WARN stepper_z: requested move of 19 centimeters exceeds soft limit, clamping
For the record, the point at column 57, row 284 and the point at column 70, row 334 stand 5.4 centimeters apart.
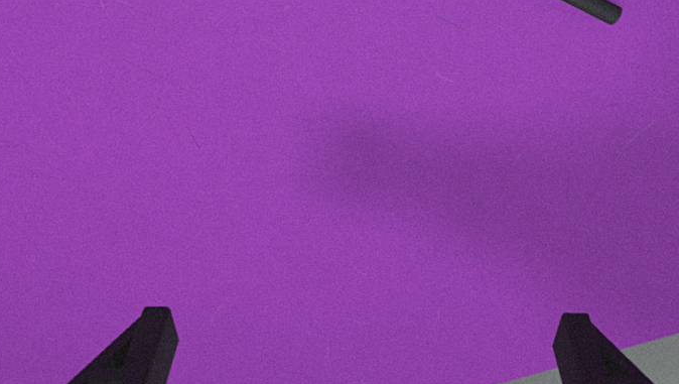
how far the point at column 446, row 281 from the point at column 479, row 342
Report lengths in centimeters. Measured point to point, the point at column 446, row 281 and the point at column 479, row 342 are 6.6 centimeters apart.
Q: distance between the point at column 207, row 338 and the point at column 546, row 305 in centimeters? As the crow flies, the point at column 207, row 338 to the point at column 546, row 305 is 21.6 centimeters.
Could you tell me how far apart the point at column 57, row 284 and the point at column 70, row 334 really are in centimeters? The distance from the point at column 57, row 284 to the point at column 70, row 334 is 5.4 centimeters.
